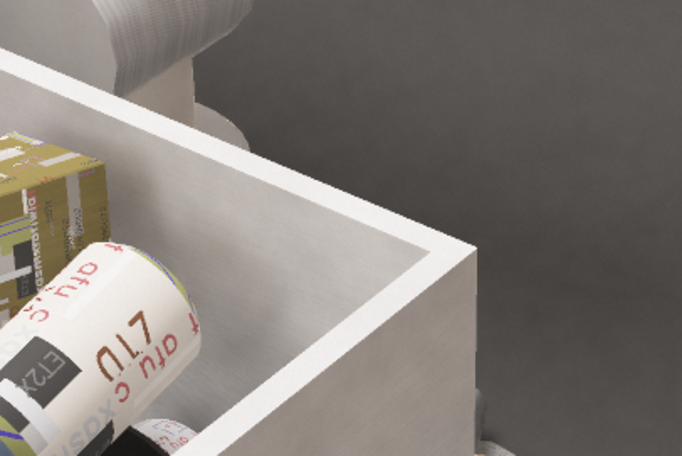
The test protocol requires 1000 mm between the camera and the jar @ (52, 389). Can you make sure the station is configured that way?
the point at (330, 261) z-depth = 1051 mm
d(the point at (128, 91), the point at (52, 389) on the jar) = 355 mm
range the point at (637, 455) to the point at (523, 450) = 53 mm
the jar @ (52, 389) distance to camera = 990 mm
